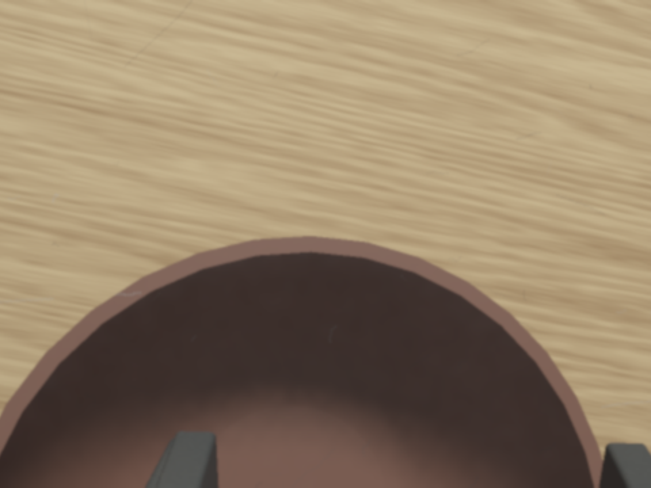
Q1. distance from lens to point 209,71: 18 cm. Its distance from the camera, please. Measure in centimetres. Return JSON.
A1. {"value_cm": 18}

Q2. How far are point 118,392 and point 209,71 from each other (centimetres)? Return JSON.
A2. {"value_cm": 7.7}

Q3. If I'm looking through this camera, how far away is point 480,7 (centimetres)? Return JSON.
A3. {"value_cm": 19}

